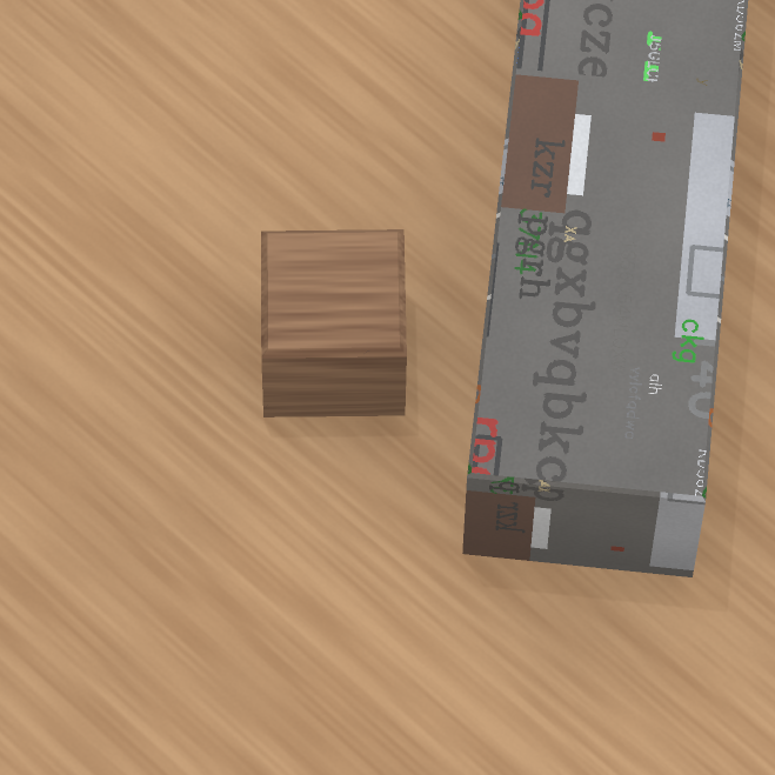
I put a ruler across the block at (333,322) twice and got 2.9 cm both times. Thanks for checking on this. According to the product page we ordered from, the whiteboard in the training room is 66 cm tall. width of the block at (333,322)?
Width-wise, the block at (333,322) comes in at 2.9 cm.
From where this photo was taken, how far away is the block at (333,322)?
The z-distance from the camera to the block at (333,322) is 88.1 cm.
